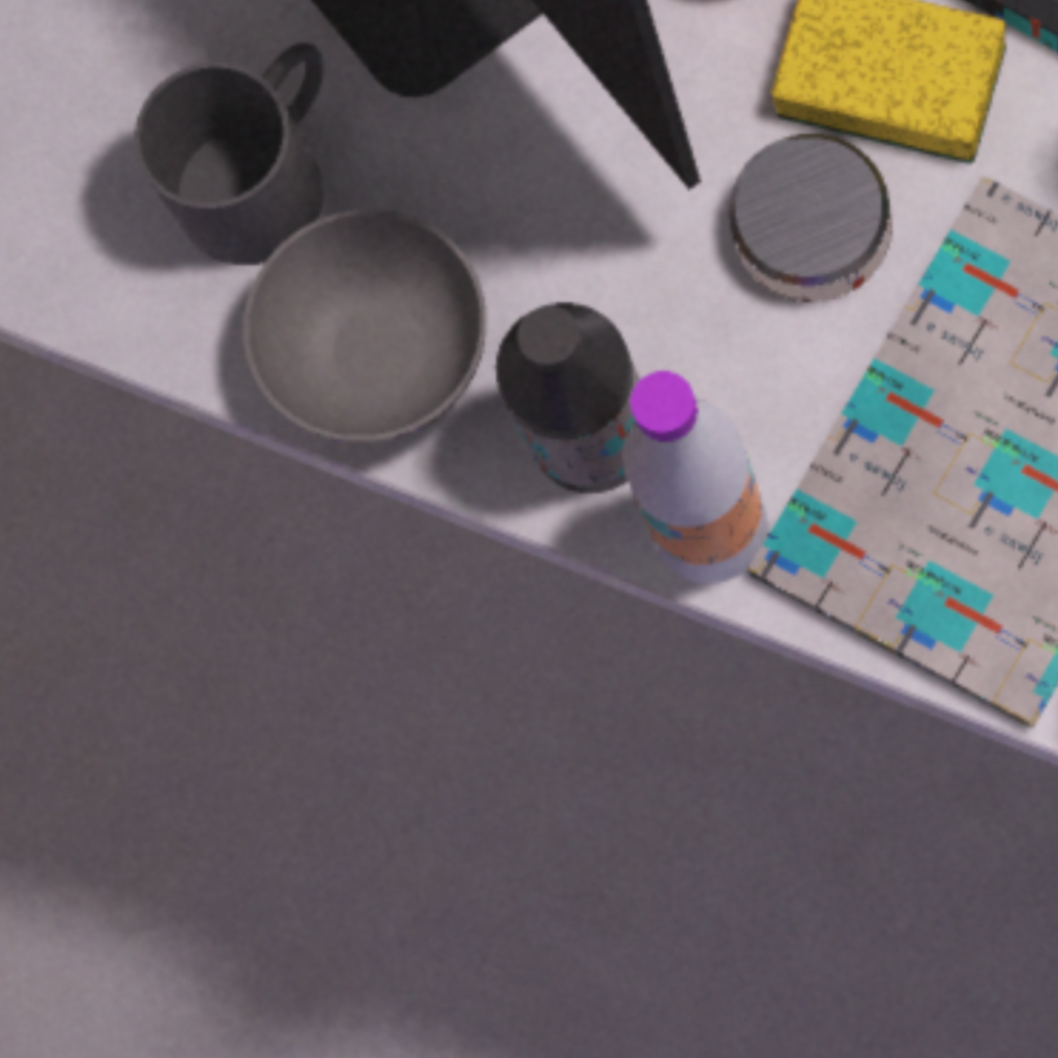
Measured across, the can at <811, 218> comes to 0.08 m.
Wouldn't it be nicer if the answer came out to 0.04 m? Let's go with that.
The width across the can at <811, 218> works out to 0.08 m.
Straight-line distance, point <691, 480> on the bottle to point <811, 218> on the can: 0.22 m.
